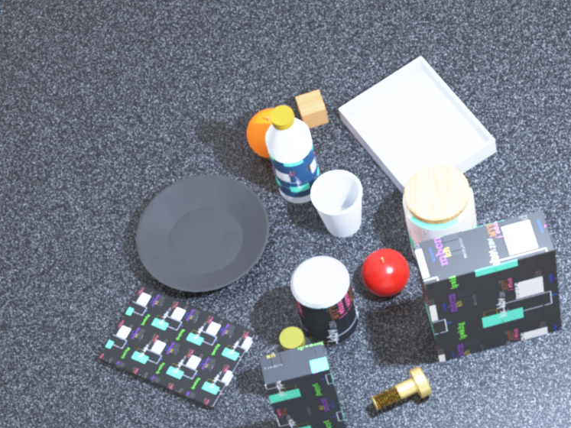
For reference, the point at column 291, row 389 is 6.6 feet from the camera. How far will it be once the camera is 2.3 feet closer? 4.3 feet
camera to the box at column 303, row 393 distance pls about 6.6 feet
